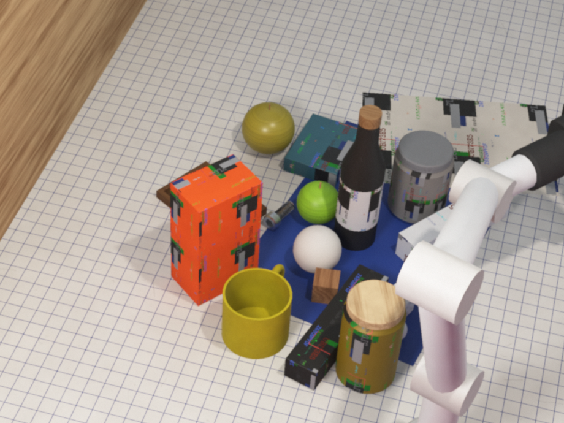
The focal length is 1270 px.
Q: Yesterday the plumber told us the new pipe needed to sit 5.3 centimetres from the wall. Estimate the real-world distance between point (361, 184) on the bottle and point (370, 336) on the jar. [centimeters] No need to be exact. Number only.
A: 25
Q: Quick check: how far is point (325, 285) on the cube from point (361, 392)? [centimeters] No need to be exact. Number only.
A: 16
